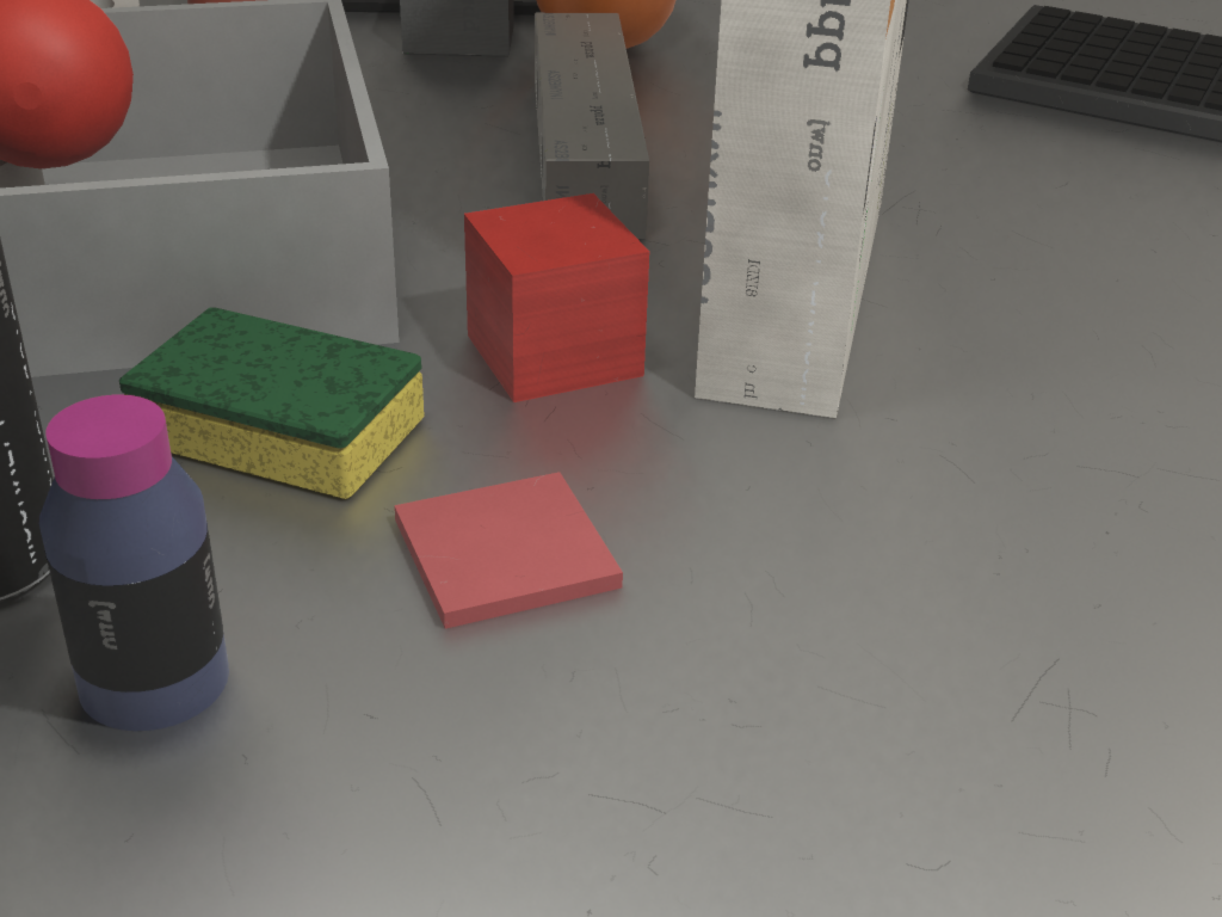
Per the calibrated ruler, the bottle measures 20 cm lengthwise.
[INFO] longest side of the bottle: 20 cm
